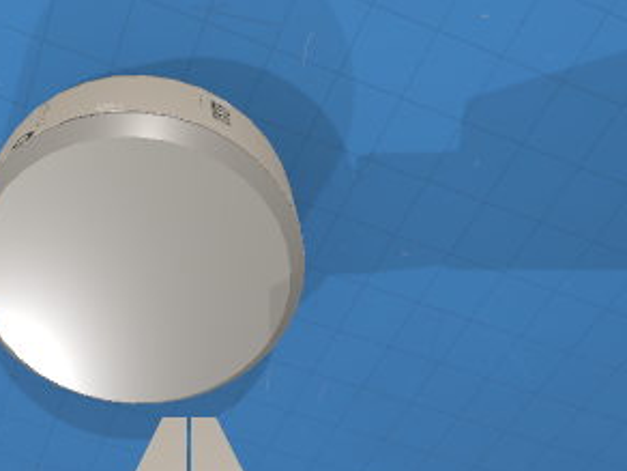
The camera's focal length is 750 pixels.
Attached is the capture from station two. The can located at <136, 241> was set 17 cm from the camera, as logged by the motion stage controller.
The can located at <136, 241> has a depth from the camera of 17 cm.
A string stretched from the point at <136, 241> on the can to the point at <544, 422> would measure 16.2 cm.
